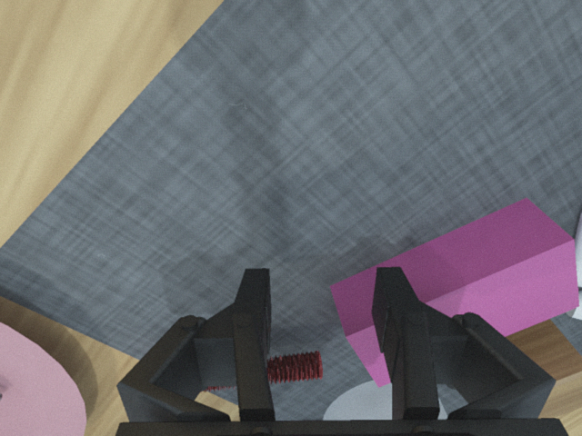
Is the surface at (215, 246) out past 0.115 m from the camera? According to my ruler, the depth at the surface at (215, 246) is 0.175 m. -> yes
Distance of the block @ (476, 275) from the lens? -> 0.167 m from the camera.
